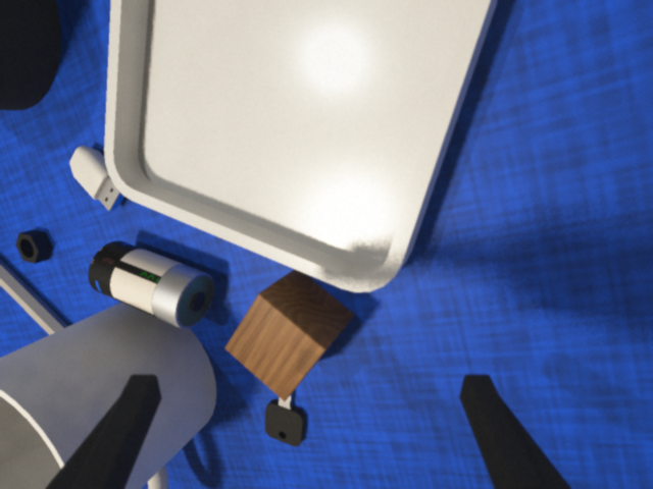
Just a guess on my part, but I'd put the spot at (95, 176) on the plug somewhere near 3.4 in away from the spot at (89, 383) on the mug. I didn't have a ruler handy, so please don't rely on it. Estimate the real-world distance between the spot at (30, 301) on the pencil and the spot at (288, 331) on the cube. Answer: 7.3 in
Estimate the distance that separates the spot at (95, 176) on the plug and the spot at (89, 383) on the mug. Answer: 3.6 in
